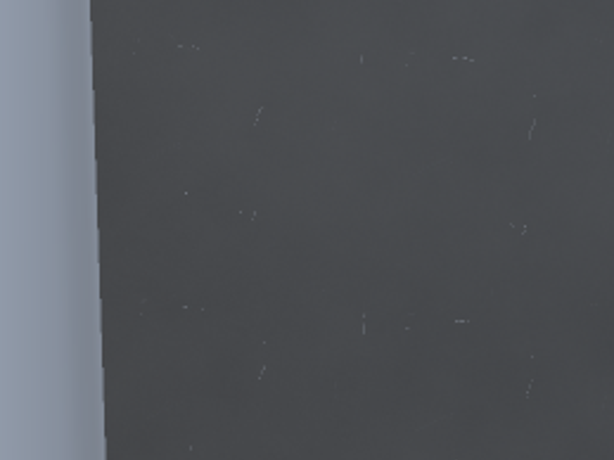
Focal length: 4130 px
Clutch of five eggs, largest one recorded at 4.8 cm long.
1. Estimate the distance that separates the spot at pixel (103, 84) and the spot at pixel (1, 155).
60.8 cm
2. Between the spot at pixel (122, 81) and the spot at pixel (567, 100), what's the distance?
9.9 cm
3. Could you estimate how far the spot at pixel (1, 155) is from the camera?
30.9 cm
